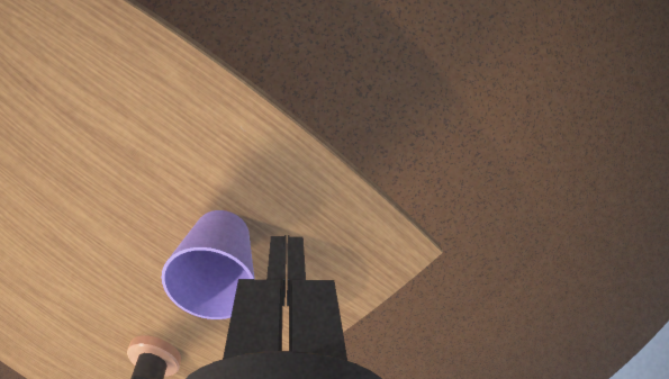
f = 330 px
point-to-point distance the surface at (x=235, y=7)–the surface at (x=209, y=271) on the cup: 74 cm
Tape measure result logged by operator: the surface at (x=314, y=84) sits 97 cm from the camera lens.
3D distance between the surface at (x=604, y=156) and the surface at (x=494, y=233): 71 cm
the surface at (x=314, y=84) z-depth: 97 cm
